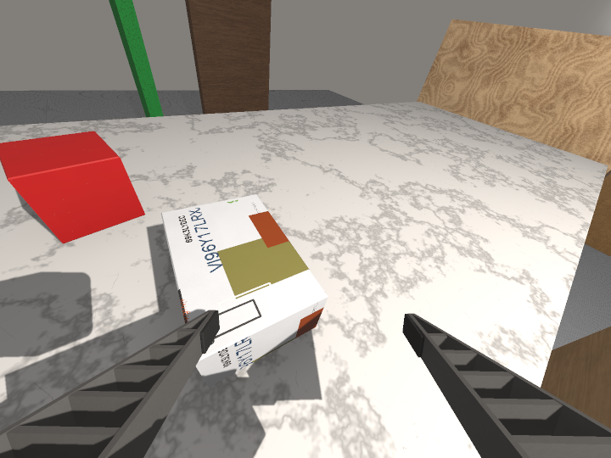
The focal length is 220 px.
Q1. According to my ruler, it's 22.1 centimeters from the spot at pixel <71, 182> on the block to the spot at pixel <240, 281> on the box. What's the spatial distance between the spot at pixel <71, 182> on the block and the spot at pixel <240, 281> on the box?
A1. 22.1 centimeters

